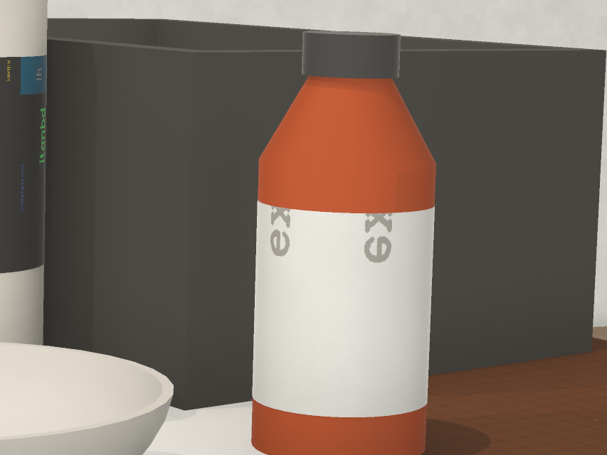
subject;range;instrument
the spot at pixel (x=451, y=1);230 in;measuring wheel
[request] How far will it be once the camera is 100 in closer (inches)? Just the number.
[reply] 130
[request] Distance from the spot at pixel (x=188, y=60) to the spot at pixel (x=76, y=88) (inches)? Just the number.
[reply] 3.4
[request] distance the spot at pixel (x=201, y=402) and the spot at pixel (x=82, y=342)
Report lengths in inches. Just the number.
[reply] 3.2
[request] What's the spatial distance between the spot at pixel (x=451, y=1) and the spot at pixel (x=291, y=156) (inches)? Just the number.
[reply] 202
